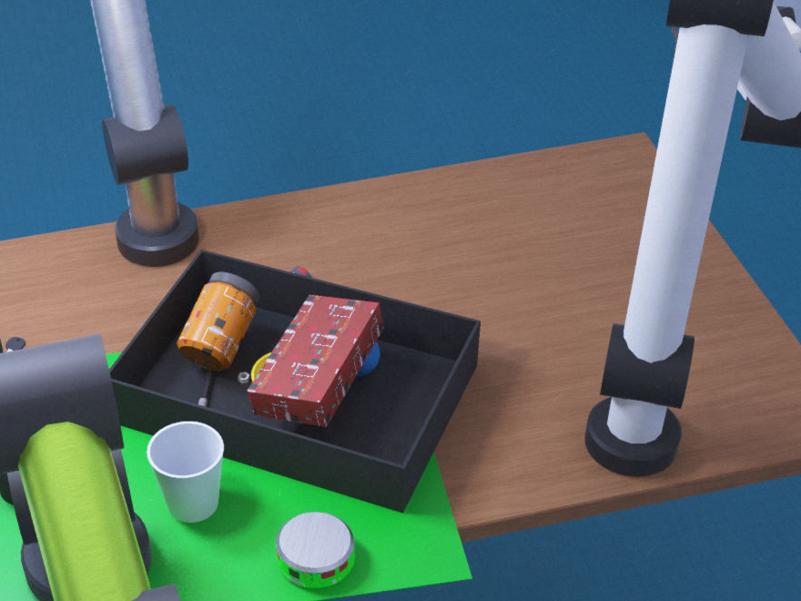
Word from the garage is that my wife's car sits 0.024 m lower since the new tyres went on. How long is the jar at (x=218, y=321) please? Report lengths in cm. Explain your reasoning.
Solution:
Distance from the camera ≈ 165.8 cm
Edges: (198, 364), (239, 277)
Apparent span = √((239 − 198)² + (364 − 277)²) = 96 px
Focal length ≈ 1350 px
Actual span = distance from the camera × apparent span ÷ focal length = 165.8 × 96 ÷ 1350 = 11.8 cm
